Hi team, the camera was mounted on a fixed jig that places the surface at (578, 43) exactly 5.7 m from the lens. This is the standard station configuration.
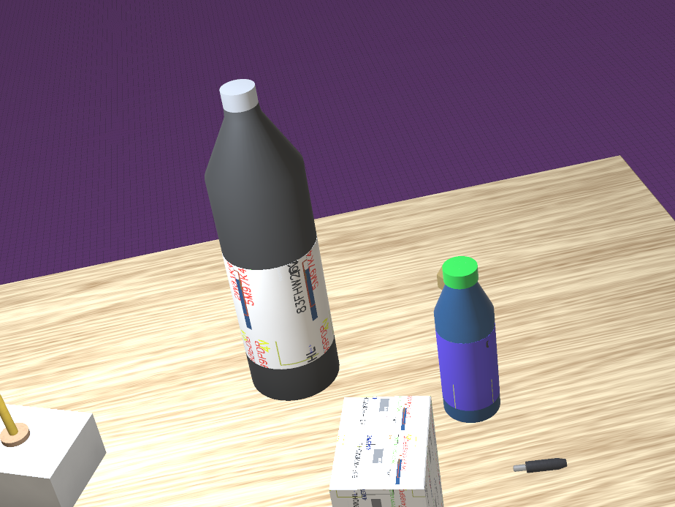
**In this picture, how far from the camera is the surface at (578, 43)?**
5.7 m.

